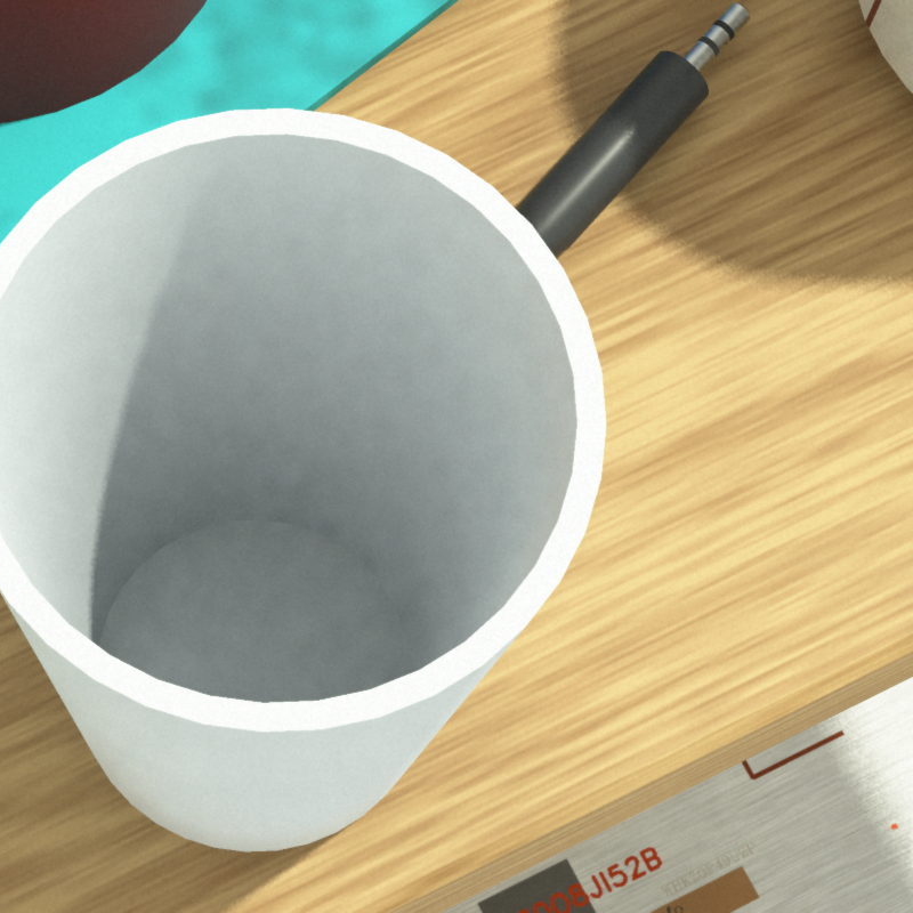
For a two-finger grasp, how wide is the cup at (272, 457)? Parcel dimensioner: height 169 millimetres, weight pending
69 millimetres
